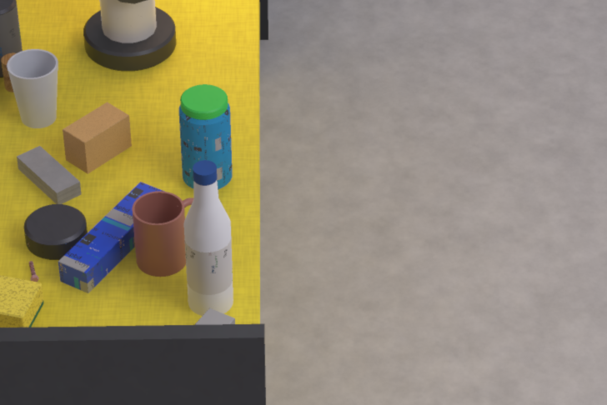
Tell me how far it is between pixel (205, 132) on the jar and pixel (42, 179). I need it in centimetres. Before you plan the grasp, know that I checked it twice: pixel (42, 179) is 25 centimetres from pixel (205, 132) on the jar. 25 centimetres
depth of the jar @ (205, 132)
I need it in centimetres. 261 centimetres
